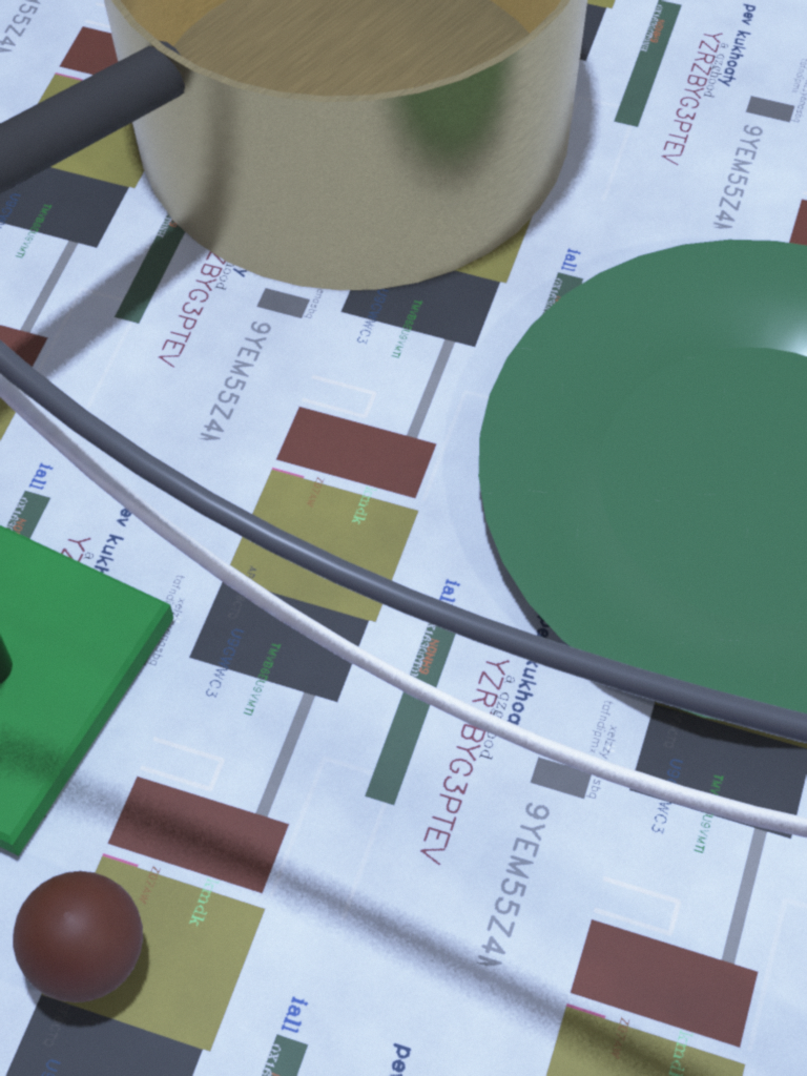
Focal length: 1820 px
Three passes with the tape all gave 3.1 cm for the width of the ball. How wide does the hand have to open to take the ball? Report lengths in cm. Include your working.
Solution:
Actual span = 3.1 cm (from the question)
There's nothing to calculate: the width is 3.1 cm.
